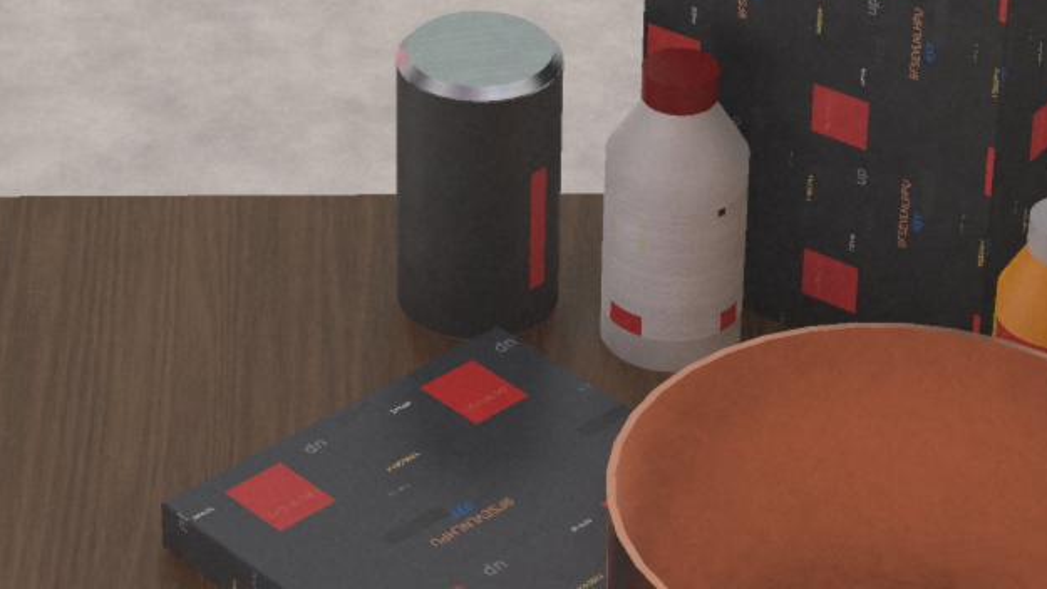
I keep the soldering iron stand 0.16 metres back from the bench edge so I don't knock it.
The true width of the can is 0.06 metres.
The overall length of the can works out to 0.13 metres.
